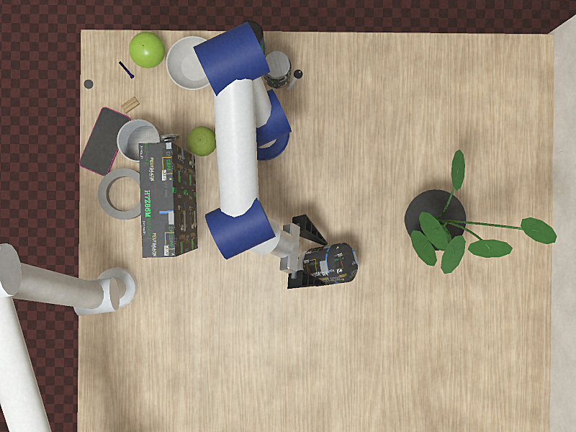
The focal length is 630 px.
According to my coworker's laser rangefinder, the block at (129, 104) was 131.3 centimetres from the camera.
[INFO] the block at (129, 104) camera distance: 131.3 centimetres.
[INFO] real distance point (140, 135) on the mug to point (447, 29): 128.6 centimetres.
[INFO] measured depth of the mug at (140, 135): 132 centimetres.
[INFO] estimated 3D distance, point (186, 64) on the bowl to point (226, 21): 90.6 centimetres.
